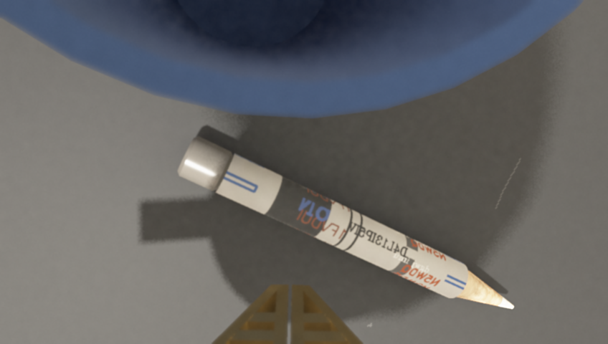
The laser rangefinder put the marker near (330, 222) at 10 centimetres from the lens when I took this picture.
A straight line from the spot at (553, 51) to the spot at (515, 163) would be 3 centimetres long.
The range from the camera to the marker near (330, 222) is 10 centimetres.
